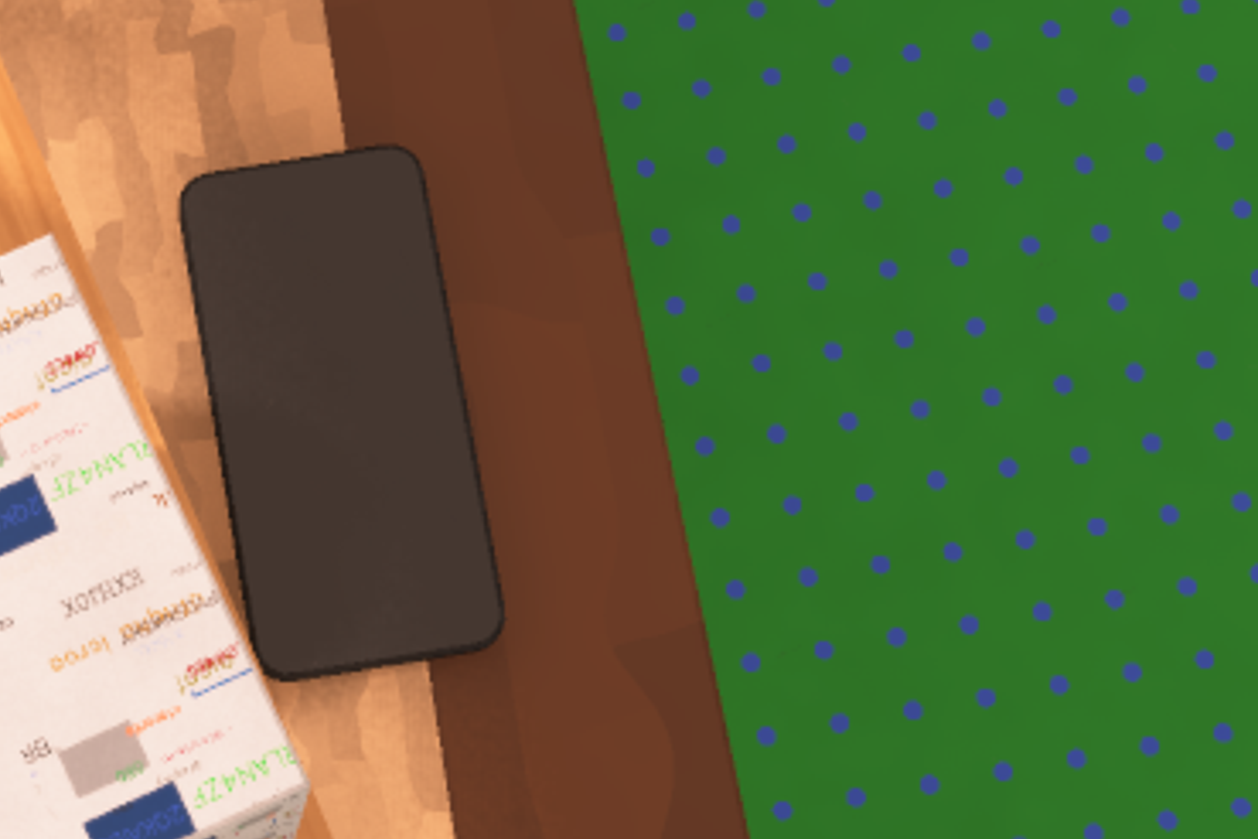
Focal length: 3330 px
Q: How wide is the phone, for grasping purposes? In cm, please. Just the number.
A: 7.6
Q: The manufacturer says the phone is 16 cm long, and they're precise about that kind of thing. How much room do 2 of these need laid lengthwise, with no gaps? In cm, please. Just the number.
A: 32
